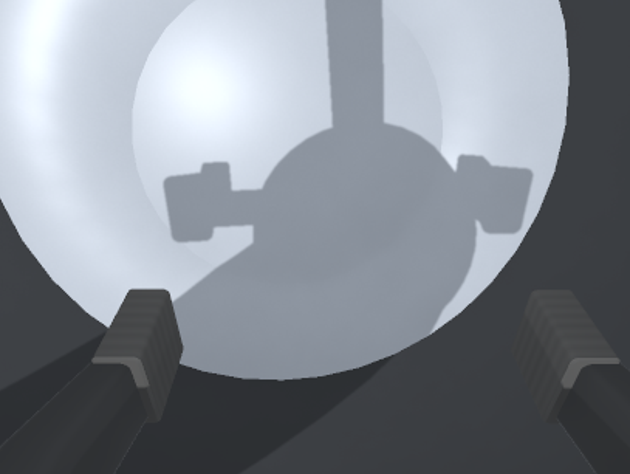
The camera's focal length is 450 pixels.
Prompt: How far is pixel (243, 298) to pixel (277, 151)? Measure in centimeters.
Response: 6.6cm

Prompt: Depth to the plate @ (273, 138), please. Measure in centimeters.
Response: 17.3cm

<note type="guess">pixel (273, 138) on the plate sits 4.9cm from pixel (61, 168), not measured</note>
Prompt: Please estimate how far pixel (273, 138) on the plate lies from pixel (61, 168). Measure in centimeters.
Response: 7.6cm

